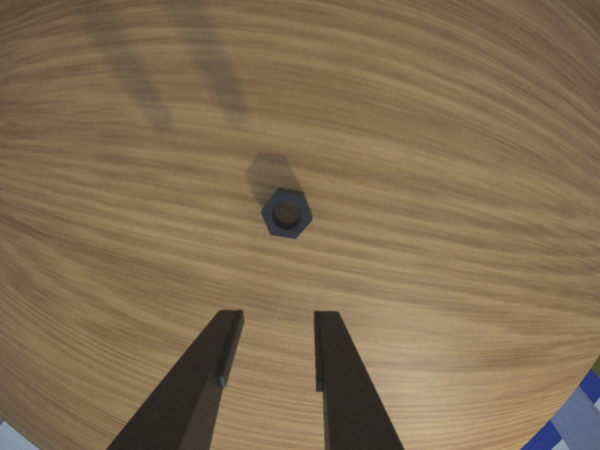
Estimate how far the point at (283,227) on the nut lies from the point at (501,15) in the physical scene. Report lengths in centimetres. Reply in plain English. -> Looks like 16.3 cm.
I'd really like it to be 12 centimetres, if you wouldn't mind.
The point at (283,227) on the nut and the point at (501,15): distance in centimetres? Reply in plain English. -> I'd say 16.3 cm.
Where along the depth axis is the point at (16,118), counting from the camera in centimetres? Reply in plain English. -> Roughly 11.2 cm from the viewpoint.
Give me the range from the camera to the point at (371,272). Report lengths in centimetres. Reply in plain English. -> The depth is 13.5 cm.
